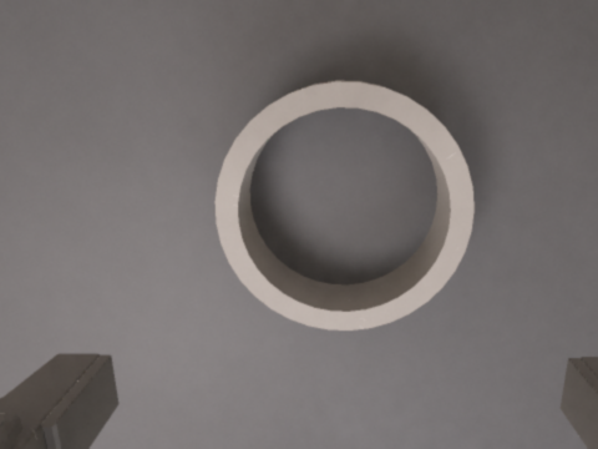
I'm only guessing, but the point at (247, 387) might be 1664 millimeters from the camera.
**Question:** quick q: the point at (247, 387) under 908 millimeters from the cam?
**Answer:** Yes.

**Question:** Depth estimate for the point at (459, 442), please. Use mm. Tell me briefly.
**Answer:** Maybe 224 millimeters.

